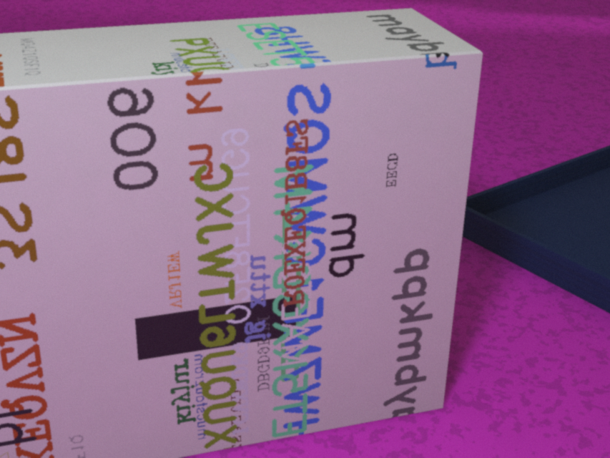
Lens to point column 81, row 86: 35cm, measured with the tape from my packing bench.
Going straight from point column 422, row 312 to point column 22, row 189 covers 20cm.
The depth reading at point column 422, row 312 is 45cm.
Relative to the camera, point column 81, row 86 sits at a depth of 35cm.
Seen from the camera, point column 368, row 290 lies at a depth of 43cm.
